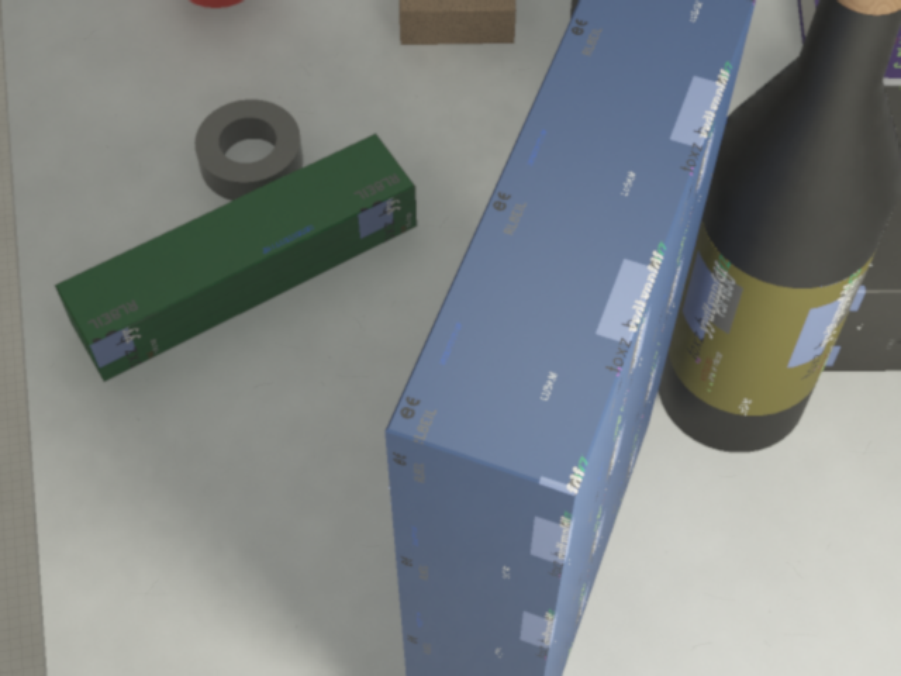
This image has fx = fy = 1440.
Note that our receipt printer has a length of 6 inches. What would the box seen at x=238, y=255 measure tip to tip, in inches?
7.4
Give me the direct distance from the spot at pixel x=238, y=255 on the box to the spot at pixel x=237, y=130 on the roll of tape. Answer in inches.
4.3
